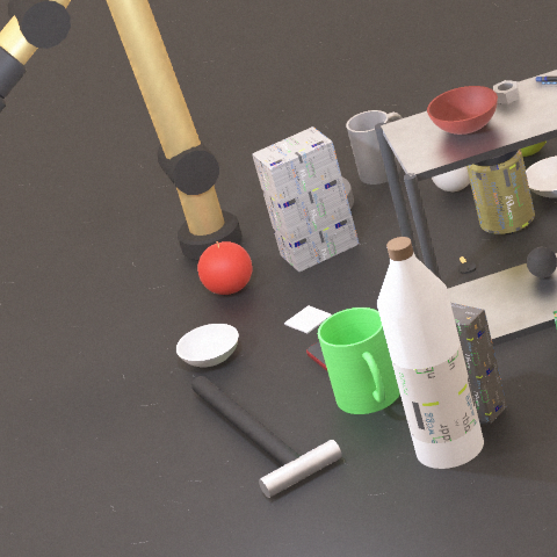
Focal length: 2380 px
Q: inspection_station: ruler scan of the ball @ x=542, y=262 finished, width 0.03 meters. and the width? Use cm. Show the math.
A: Real span = 3.0 cm (your figure)
No estimate is needed, so the answer is 3.0 cm.
